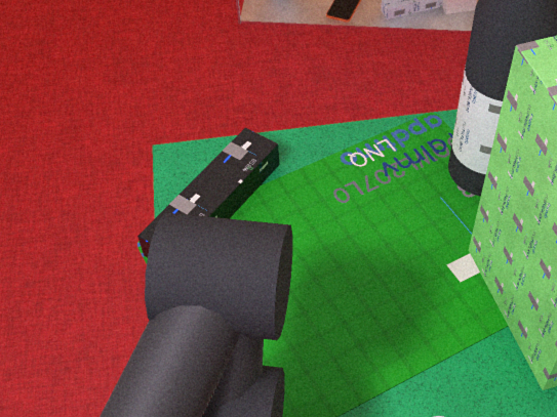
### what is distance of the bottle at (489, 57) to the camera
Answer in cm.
I'd estimate 80.1 centimeters.

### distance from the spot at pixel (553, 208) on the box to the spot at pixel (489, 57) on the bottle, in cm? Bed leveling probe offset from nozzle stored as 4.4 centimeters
About 19 centimeters.

